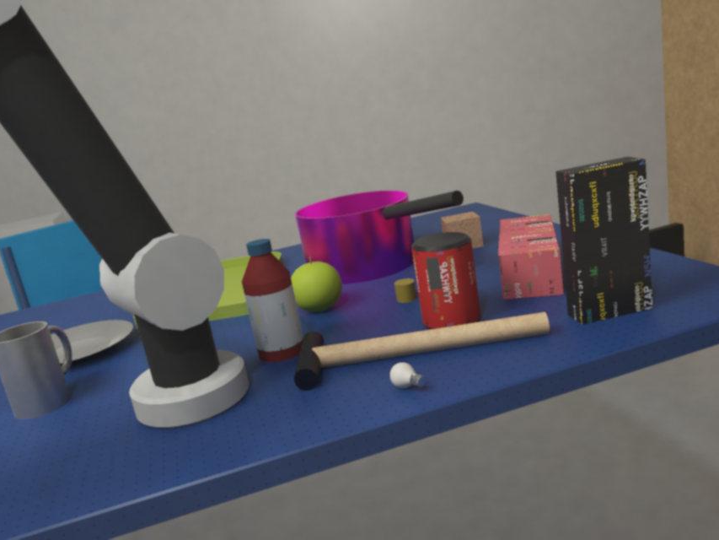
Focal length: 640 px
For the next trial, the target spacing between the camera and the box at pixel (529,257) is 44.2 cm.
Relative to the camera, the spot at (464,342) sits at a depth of 73.2 cm.
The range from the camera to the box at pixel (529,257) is 84.2 cm.
